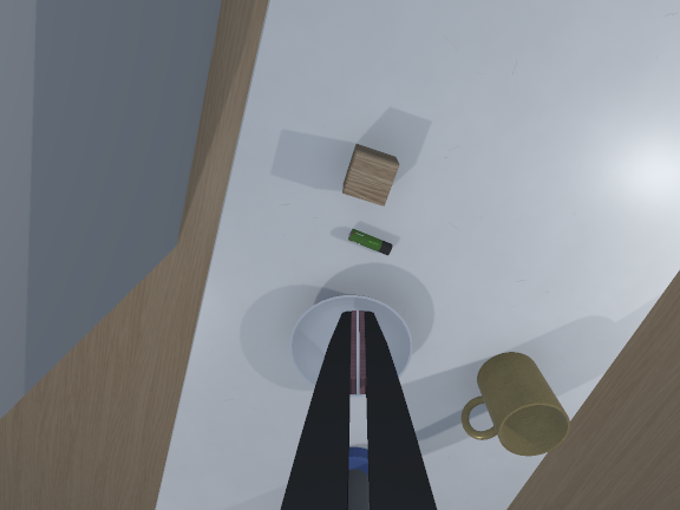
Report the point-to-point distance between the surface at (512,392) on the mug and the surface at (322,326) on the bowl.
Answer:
240 mm
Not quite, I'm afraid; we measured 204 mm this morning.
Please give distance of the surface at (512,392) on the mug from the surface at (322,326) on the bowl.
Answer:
204 mm
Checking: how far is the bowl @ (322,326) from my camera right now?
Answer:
454 mm
